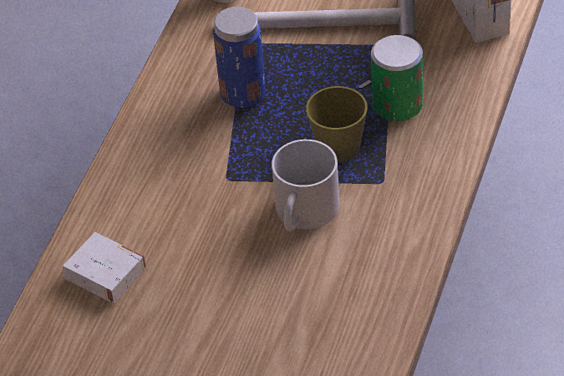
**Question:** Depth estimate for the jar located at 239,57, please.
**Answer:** 9 feet or so.

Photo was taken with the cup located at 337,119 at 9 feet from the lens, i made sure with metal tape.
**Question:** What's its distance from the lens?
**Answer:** Using the given value, 9 feet.

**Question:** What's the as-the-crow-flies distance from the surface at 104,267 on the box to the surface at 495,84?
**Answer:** It comes to 2 feet.

